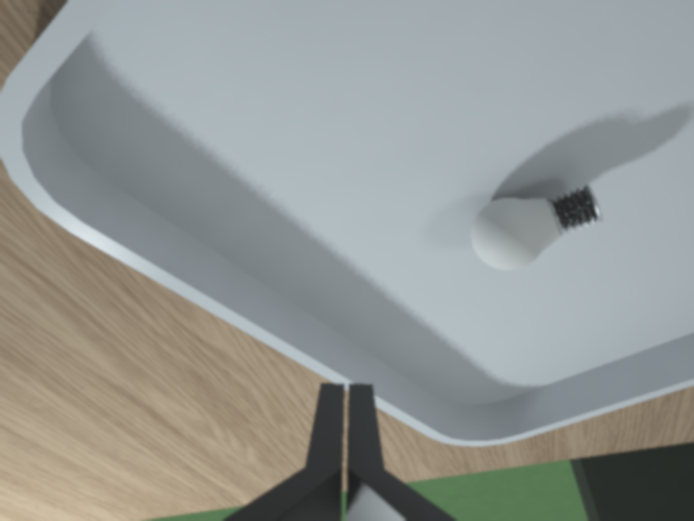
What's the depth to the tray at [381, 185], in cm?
18.7 cm
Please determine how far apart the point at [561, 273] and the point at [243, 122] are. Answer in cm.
14.6 cm
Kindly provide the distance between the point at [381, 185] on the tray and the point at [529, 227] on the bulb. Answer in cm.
5.2 cm
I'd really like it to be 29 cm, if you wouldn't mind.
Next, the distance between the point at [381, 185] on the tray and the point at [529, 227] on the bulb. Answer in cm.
5.2 cm
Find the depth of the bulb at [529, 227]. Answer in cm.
17.6 cm
